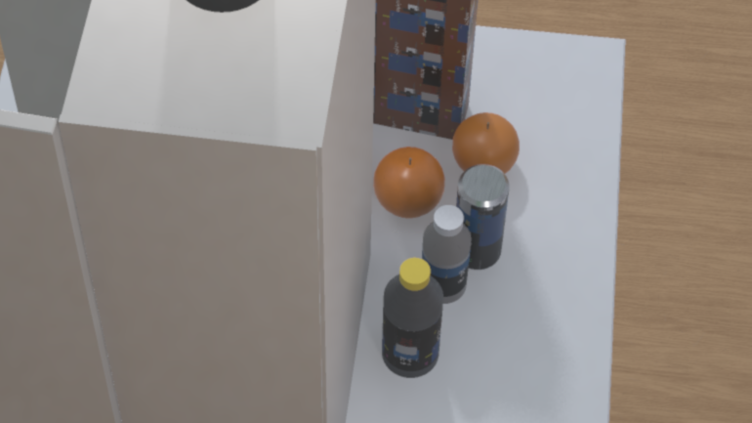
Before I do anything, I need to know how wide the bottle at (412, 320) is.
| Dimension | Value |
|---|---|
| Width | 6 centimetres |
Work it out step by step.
Real size ≈ 6.0 cm (your figure)
No estimate is needed, so the answer is 6.0 cm.
